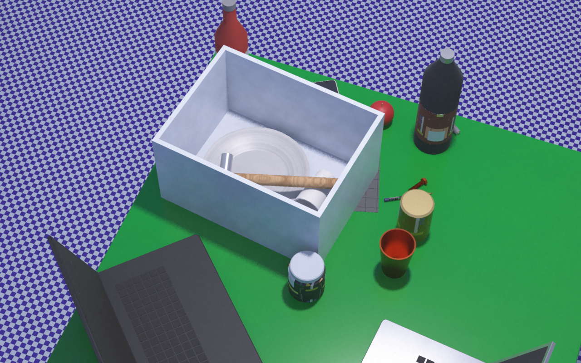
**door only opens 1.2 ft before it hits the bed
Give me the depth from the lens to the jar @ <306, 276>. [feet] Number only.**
7.8

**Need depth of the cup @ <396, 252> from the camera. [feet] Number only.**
8.2

